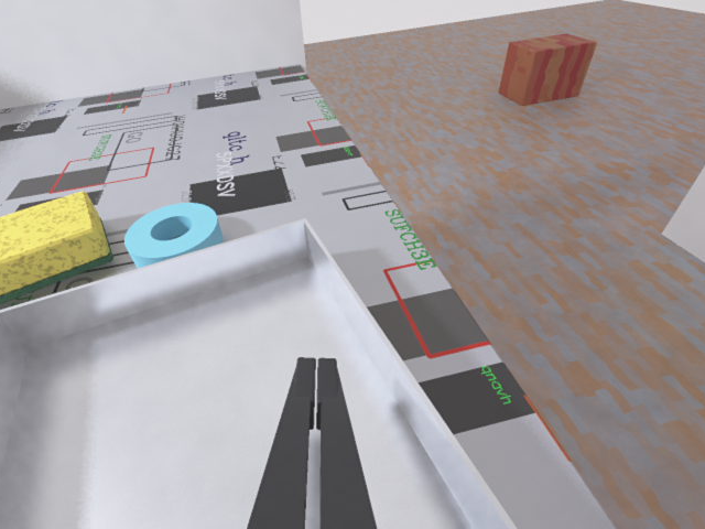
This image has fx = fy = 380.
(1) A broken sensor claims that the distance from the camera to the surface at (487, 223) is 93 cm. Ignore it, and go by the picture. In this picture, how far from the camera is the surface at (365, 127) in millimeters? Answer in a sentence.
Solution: The surface at (365, 127) is at a depth of 2382 millimeters.
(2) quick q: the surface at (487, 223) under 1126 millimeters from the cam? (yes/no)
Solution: no
